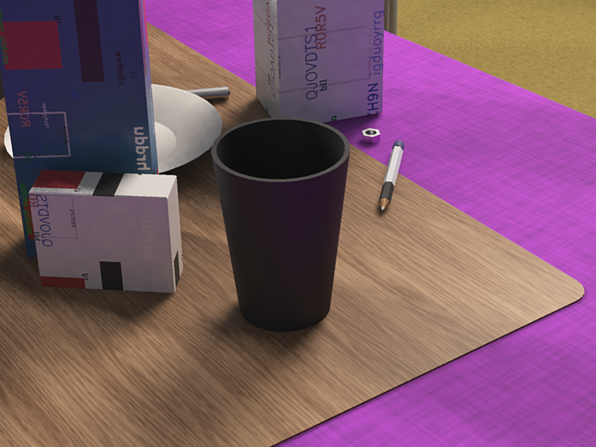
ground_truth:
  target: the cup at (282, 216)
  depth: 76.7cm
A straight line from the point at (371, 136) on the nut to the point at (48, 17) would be 30.7cm long.
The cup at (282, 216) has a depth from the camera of 76.7cm.
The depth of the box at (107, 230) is 83.9cm.
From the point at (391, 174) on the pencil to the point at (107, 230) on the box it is 23.2cm.
